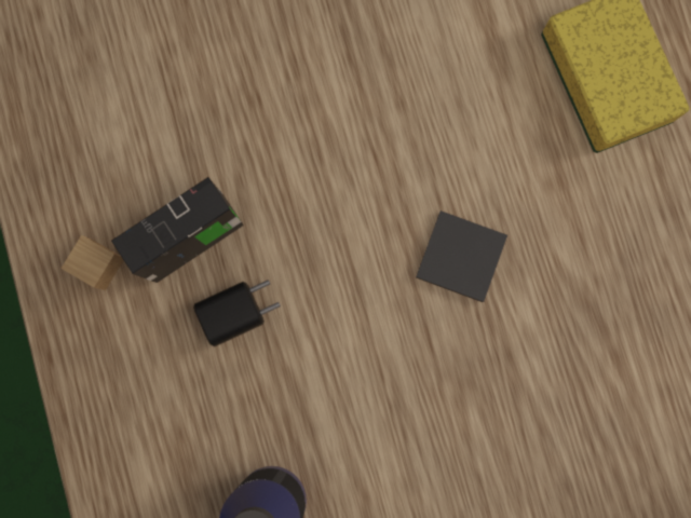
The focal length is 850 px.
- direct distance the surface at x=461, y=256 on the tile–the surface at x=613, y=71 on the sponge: 7.2 in
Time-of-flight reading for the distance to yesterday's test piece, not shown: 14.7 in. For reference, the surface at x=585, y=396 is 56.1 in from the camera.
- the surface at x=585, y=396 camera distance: 56.1 in
